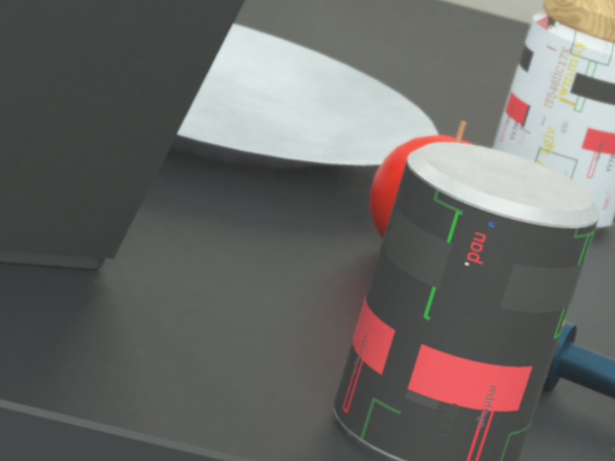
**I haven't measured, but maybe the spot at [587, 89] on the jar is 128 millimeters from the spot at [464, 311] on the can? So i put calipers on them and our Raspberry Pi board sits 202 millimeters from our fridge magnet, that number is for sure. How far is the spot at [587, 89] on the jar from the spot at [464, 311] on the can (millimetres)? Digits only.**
377

